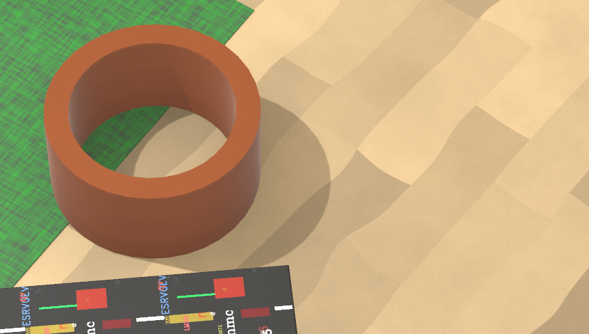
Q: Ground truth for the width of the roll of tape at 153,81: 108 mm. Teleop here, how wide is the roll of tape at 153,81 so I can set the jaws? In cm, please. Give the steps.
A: Physical span = 10.8 cm (your figure)
No estimate is needed, so the answer is 10.8 cm.
